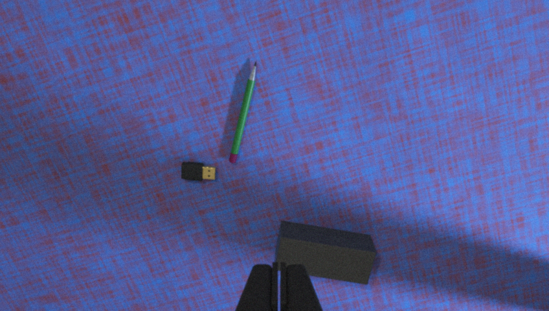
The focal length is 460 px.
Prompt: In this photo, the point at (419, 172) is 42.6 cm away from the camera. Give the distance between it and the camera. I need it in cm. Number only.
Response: 42.6

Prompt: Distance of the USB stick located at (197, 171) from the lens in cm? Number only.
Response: 42.1

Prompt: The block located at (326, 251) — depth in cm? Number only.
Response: 41.7

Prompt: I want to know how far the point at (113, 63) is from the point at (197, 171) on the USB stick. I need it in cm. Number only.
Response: 12

